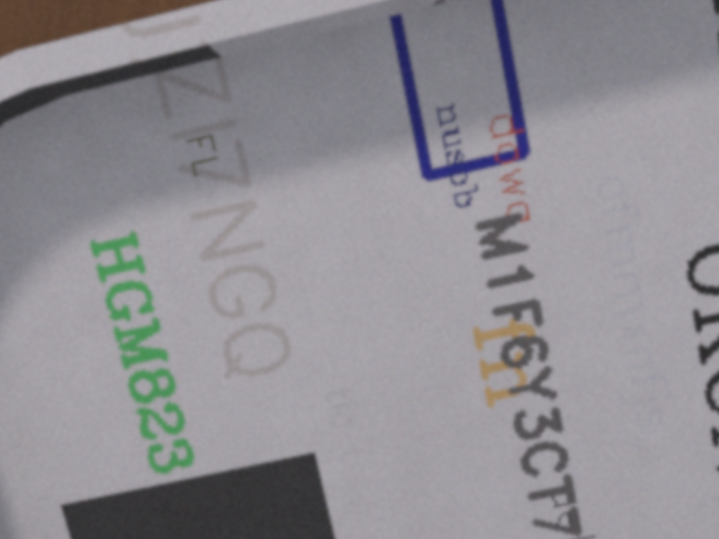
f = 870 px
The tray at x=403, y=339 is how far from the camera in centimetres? 13.6 cm.
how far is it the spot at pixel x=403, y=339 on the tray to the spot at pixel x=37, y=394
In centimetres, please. 5.9 cm.
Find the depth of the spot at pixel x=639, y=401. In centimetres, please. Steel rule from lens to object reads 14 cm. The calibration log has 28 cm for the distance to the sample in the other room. 14 cm.
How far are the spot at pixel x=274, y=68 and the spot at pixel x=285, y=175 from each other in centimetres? 1.6 cm.
